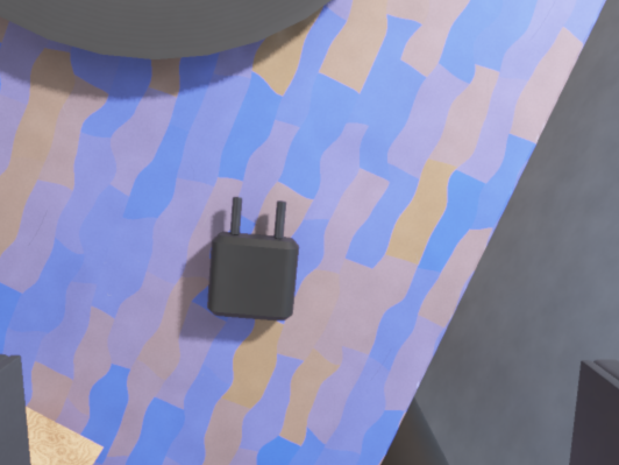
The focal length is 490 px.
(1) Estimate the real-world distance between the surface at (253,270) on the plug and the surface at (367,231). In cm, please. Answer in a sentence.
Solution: It comes to 5.6 cm.
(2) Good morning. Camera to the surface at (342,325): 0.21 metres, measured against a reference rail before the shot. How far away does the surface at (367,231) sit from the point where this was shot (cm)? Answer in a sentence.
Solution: That's 20.4 cm.
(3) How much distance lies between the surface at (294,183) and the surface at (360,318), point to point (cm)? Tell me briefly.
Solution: 6.4 cm
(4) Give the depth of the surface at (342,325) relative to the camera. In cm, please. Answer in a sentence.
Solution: That's given as 21 cm.
